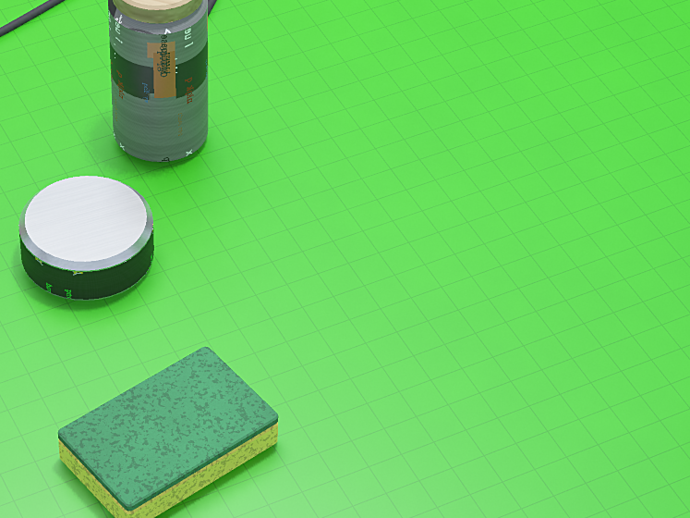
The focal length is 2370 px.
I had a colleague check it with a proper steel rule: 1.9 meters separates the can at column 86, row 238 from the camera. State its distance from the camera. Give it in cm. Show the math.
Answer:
Depth ≈ 190.0 cm (as stated)
No estimate is needed, so the answer is 190.0 cm.
